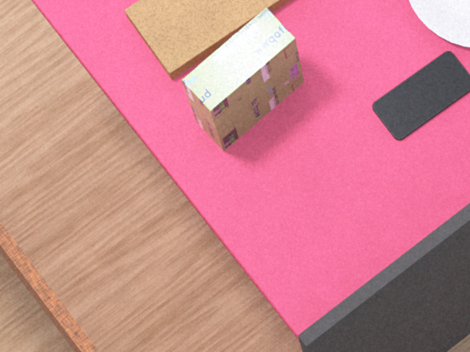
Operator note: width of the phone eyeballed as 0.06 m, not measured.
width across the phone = 0.07 m
